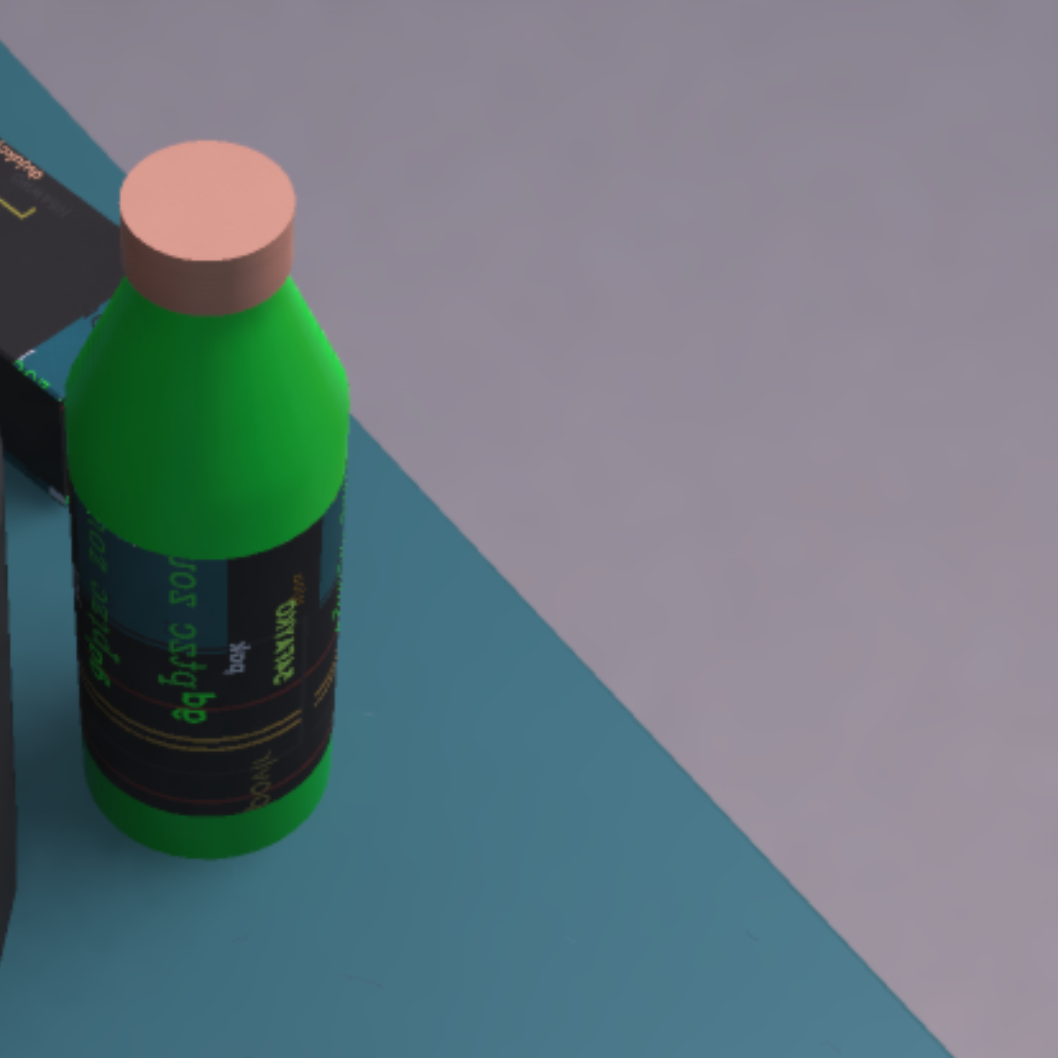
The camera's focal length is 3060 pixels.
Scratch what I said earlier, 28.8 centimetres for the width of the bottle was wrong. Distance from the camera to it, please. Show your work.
True size ≈ 5.0 cm
Opposite edges: (70, 499), (343, 499)
Size in the image = 343 − 70 = 273 px
Distance from the camera = focal length × true size ÷ size in the image = 3060 × 5.0 ÷ 273 = 56.0 cm
